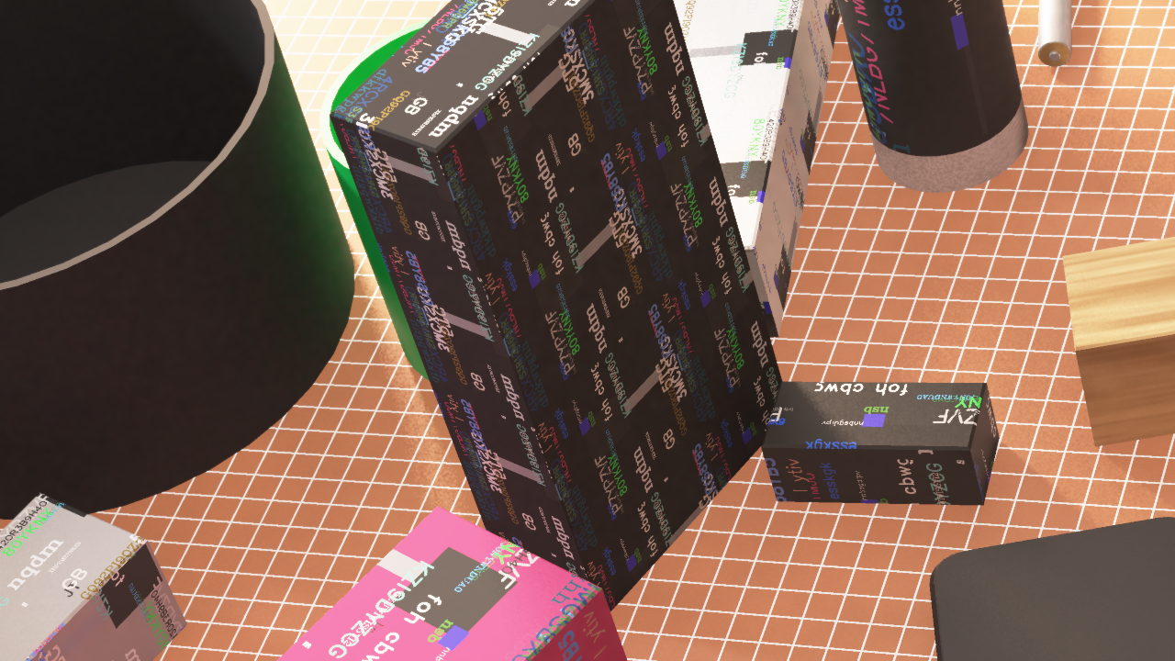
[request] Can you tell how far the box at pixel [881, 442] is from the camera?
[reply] 99 centimetres
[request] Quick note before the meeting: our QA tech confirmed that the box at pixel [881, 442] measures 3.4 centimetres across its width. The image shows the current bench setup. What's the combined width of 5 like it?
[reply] 17 centimetres
